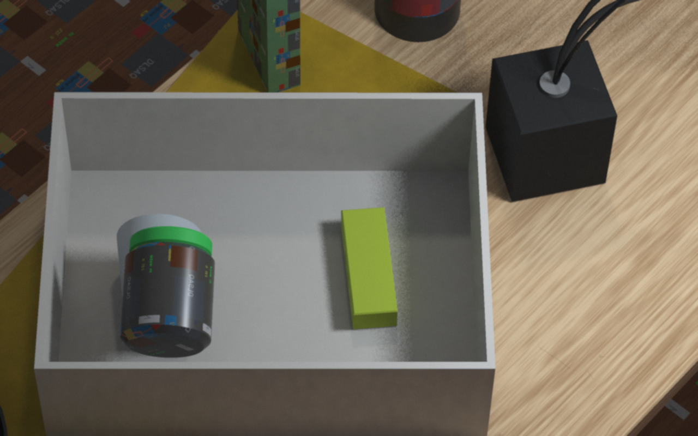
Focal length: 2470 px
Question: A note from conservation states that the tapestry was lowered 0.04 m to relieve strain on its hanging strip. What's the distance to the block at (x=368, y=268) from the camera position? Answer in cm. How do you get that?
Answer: Real span ≈ 4.2 cm
Edge pixels: (346, 270), (391, 265)
Span in pixels = sqrt((391 - 346)^2 + (270 - 265)^2) = 45 px
Distance = focal length * real span / span in pixels = 2470 * 4.2 / 45 = 230.5 cm
